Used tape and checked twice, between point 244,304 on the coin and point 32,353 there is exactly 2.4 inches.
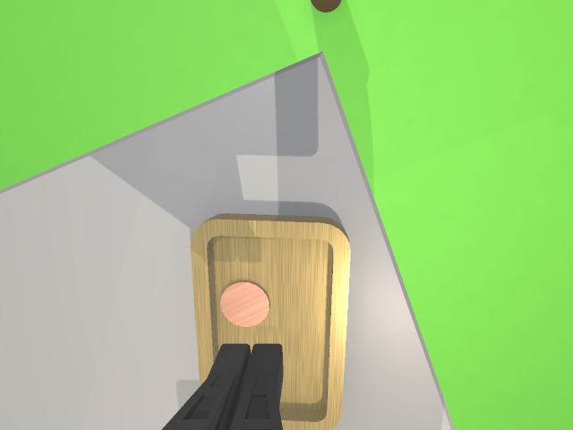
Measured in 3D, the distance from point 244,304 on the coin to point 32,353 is 2.4 inches.
